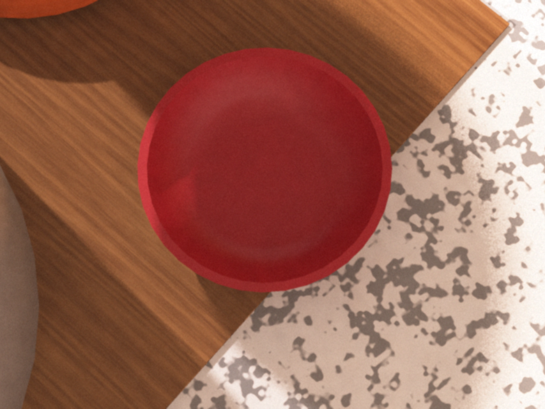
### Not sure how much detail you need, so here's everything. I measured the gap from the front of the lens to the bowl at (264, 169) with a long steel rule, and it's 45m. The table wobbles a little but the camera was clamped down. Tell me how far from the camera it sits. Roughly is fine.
That 45m doesn't fit this picture. I'd estimate 0.38m.

